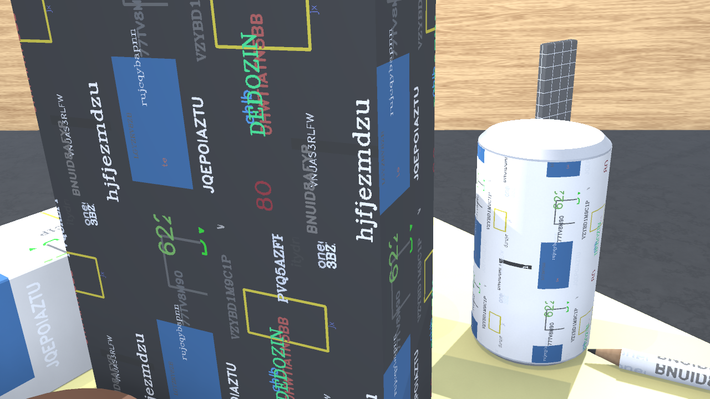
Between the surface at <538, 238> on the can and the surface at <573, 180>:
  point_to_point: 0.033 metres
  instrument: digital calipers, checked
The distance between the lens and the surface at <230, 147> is 0.231 metres.
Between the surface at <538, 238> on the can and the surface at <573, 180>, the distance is 0.033 metres.
